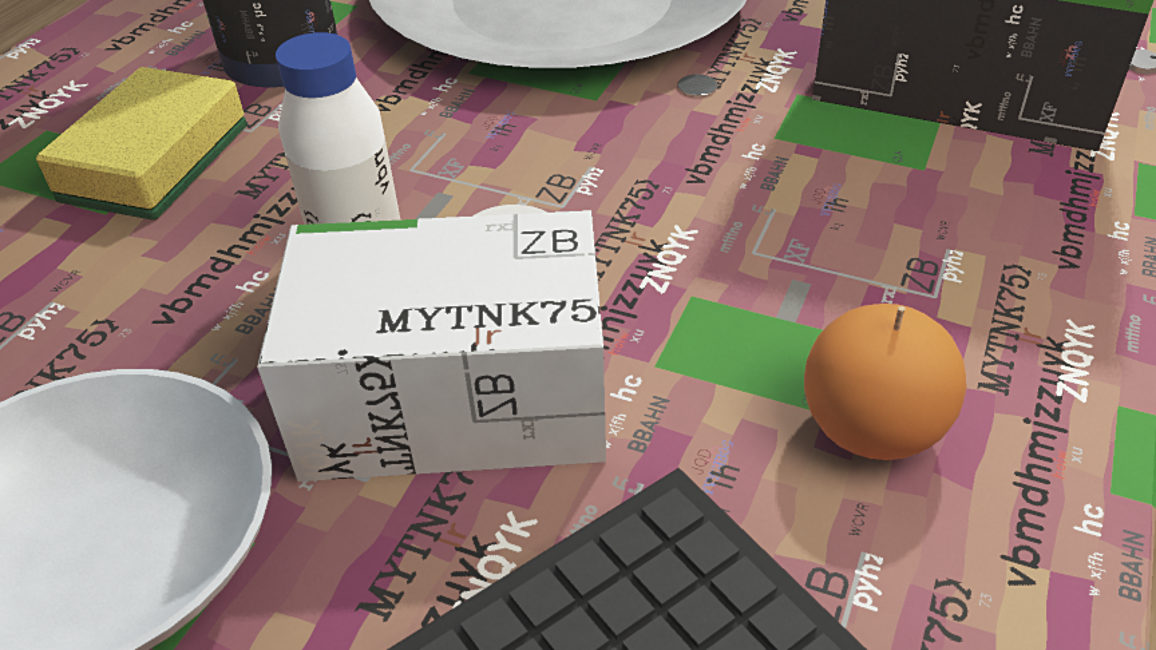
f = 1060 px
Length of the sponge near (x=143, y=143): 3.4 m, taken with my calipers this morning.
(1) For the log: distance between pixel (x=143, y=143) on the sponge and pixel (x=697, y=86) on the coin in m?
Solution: About 0.298 m.
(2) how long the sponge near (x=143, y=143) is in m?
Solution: I think there's been a mix-up: it looks like 0.1 m, not 3.4 m.
